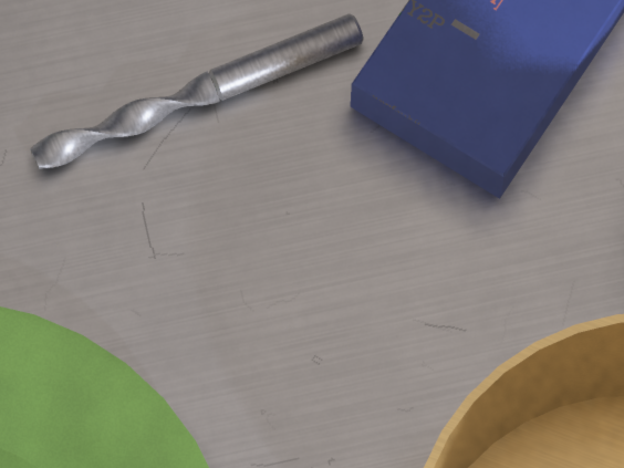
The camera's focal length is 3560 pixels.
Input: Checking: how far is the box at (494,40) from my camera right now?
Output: 4.2 ft
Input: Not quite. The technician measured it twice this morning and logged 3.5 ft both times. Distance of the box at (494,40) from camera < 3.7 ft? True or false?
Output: True
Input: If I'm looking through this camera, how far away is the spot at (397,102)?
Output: 3.5 ft
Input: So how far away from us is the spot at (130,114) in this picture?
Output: 3.5 ft
